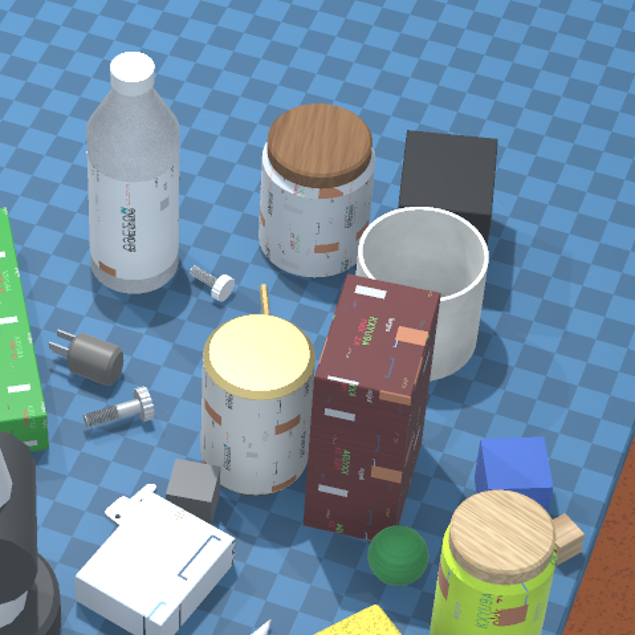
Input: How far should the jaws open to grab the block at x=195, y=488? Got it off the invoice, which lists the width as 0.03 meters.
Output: 0.03 meters
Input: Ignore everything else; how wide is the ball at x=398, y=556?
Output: 0.03 meters
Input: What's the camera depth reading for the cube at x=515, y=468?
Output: 1.48 meters
